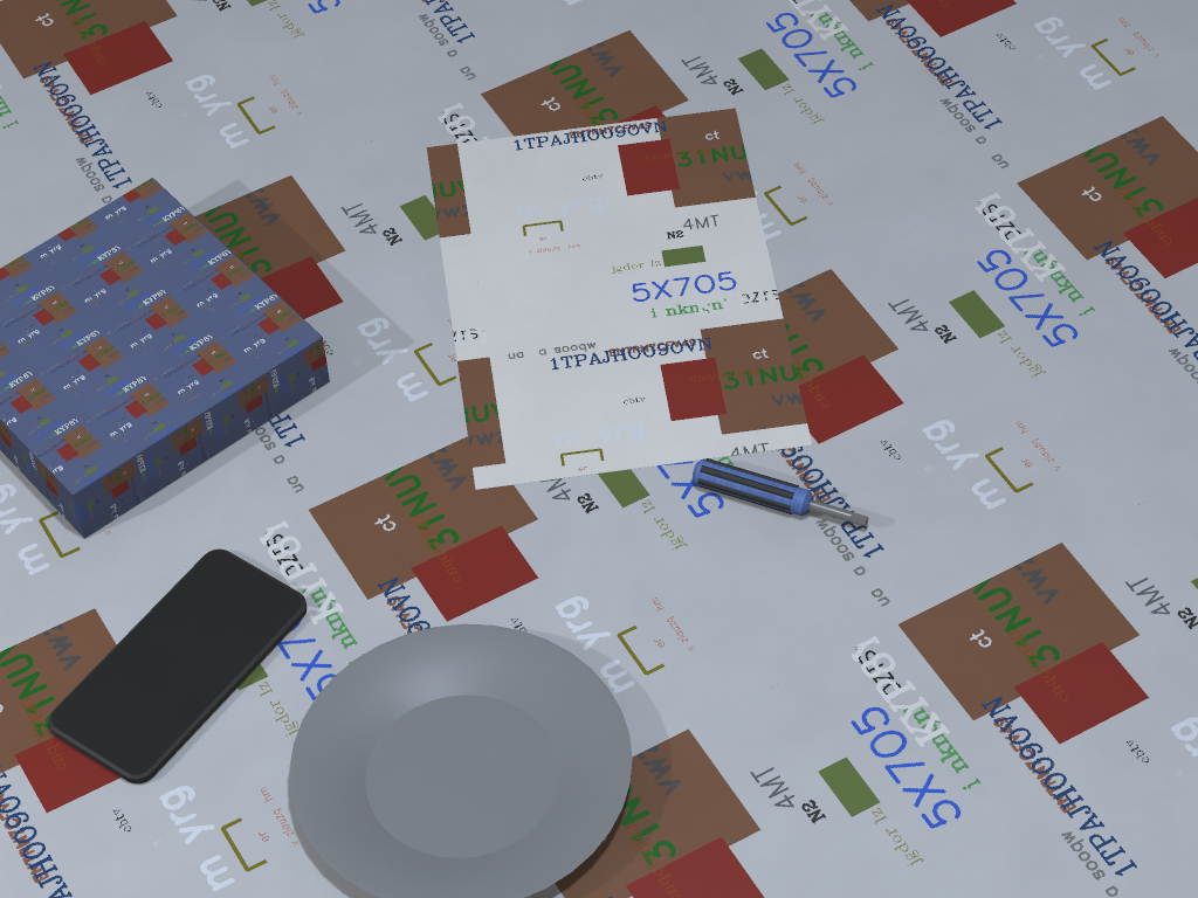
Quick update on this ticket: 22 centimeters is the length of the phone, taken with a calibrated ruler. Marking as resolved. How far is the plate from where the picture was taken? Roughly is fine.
The camera is 266 centimeters from the plate.
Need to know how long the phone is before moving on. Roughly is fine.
That's given as 22 centimeters.
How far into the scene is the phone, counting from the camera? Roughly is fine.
273 centimeters from the camera.
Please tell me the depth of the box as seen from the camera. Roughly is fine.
It's 287 centimeters away.
